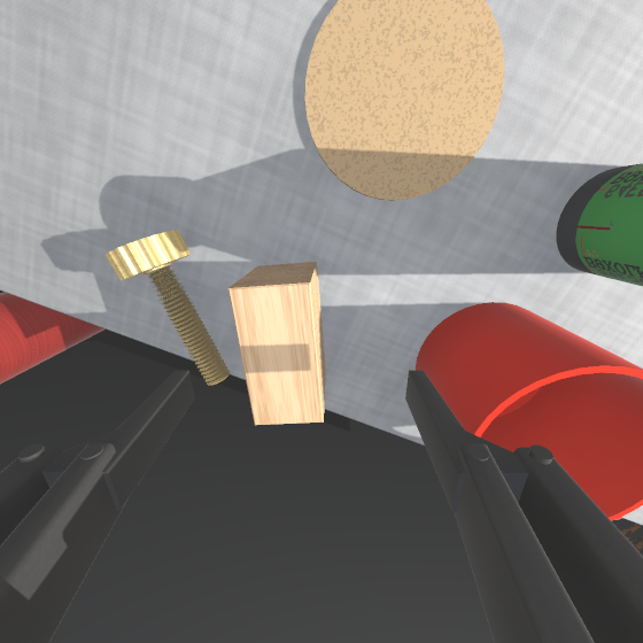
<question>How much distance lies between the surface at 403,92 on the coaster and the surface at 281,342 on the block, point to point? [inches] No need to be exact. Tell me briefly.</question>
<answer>Somewhere around 5 in.</answer>
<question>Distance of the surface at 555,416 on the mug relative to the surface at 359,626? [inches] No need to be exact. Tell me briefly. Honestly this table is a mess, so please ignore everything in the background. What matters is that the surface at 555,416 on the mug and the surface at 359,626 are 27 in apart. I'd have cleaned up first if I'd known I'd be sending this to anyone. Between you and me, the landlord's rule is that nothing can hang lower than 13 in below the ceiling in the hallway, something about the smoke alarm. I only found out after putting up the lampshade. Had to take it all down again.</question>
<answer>From what you told me, 27 in.</answer>
